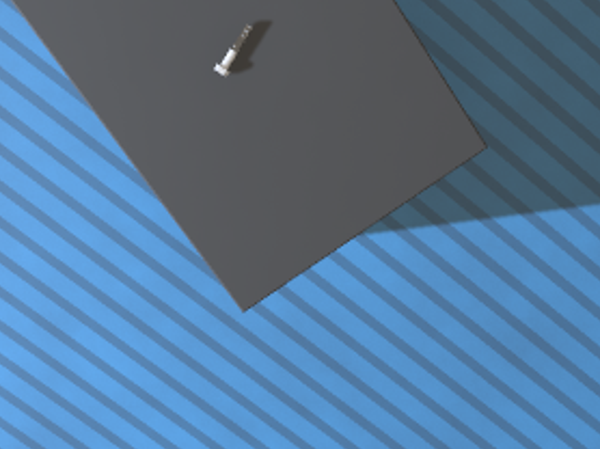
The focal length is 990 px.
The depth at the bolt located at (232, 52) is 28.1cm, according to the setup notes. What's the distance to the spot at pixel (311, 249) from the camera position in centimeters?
30.1

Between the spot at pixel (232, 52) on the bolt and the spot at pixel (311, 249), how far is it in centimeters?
6.3

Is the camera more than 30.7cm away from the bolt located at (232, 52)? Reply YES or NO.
NO

